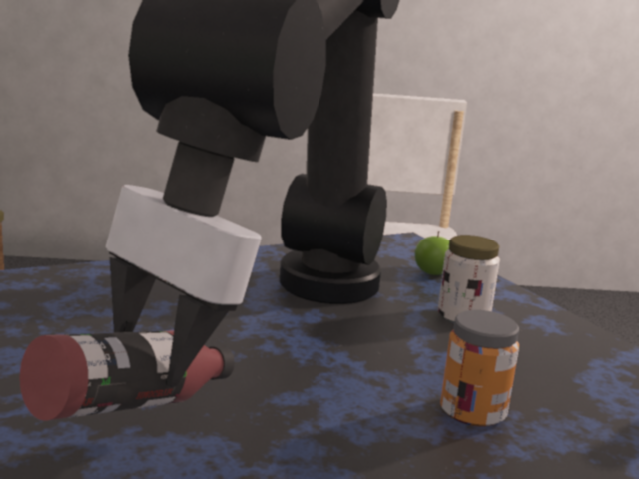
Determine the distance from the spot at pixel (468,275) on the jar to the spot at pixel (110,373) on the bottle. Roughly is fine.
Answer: Roughly 53 cm
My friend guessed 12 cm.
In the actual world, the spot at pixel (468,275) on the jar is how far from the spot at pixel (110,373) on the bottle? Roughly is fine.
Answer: Roughly 53 cm
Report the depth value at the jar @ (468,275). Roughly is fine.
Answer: Roughly 97 cm
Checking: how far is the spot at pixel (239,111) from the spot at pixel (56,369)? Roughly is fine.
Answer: Roughly 23 cm
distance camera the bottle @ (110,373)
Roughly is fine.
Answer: Roughly 57 cm
